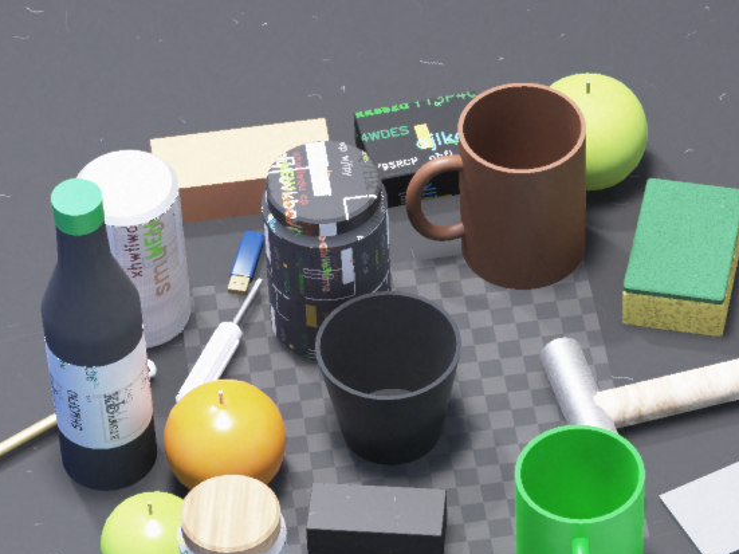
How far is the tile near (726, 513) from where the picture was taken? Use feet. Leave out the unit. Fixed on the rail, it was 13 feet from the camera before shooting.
13
